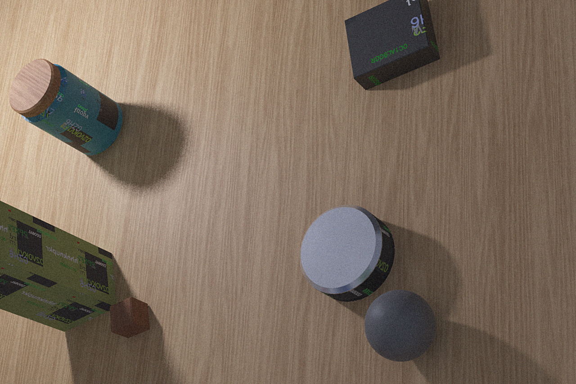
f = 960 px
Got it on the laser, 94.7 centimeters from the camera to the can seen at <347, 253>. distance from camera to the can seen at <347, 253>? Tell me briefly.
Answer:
94.7 centimeters.
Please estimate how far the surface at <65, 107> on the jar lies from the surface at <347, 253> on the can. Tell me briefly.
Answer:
Straight line: 43 centimeters.
